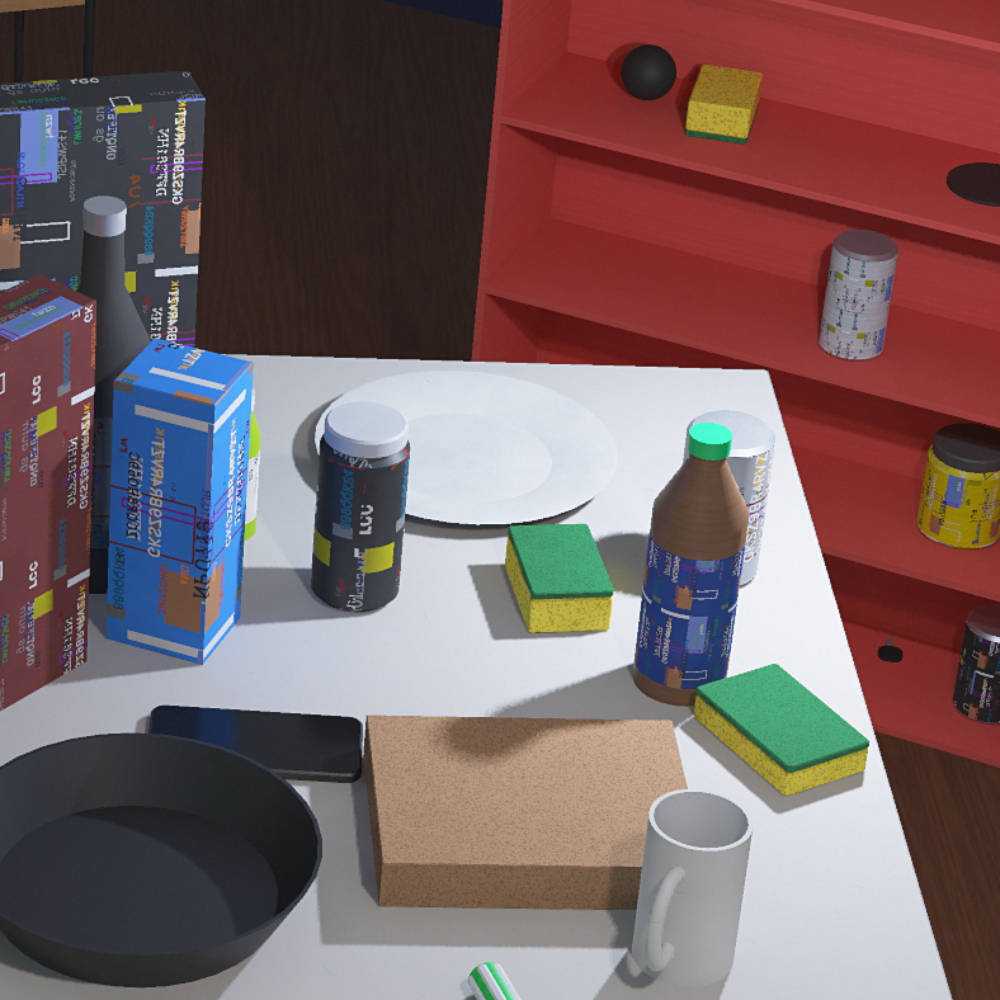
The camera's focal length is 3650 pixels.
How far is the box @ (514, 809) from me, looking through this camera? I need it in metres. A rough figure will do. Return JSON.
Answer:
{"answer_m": 2.4}
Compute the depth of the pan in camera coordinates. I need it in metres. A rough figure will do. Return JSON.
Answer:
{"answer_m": 2.4}
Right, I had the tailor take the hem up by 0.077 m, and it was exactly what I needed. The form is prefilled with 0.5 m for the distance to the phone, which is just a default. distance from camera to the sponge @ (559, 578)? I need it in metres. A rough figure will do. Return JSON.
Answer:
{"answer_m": 2.7}
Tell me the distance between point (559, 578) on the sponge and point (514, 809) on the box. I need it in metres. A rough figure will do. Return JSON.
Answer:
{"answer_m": 0.3}
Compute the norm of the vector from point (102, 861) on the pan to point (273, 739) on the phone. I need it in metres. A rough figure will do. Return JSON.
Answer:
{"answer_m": 0.2}
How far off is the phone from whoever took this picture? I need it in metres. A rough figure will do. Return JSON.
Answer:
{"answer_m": 2.5}
